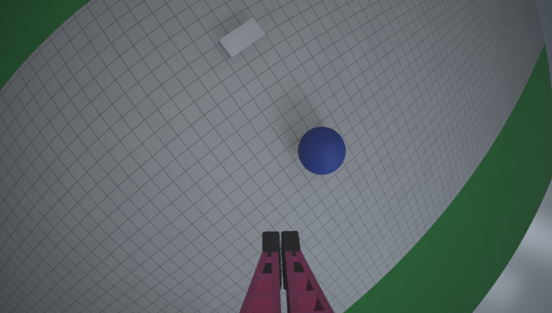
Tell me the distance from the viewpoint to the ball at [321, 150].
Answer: 28.6 cm
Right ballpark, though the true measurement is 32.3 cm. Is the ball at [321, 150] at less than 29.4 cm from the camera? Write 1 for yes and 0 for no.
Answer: 0
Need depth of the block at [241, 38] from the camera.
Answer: 30.2 cm
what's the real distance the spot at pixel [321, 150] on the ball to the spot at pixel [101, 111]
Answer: 27.6 cm
